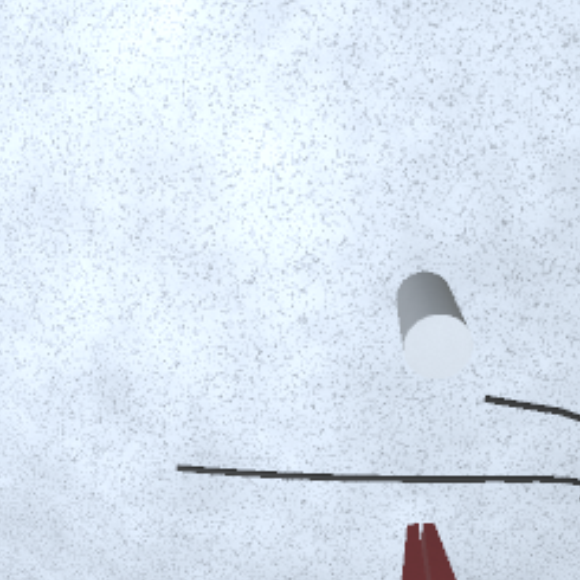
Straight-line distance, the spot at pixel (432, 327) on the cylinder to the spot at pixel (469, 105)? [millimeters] About 96 mm
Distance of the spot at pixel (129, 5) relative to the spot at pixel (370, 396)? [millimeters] About 209 mm
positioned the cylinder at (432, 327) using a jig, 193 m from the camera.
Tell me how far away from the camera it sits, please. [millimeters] Roughly 193 mm. The 193 m figure must have the wrong number or unit.
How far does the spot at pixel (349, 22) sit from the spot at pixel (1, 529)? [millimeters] About 366 mm
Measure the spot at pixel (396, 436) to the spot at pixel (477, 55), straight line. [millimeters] About 180 mm
